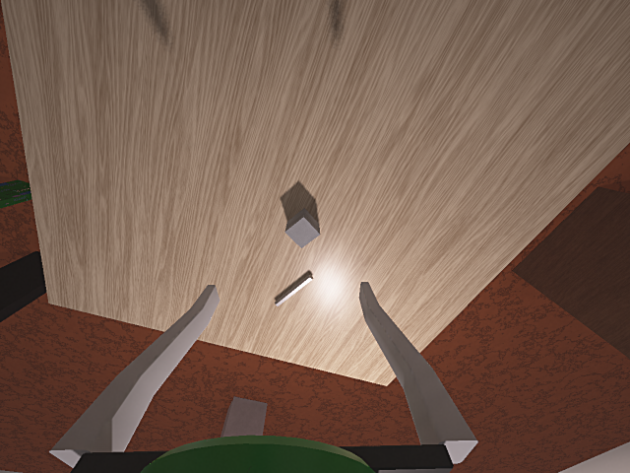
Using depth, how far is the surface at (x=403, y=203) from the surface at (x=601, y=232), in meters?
roughly 1.473 m
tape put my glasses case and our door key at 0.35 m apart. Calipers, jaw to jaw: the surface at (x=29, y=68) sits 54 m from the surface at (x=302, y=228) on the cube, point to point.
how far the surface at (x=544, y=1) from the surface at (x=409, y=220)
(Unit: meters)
roughly 0.203 m
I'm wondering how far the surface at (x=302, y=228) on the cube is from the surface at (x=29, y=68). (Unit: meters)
That 54 m doesn't fit this picture. I'd estimate 0.275 m.
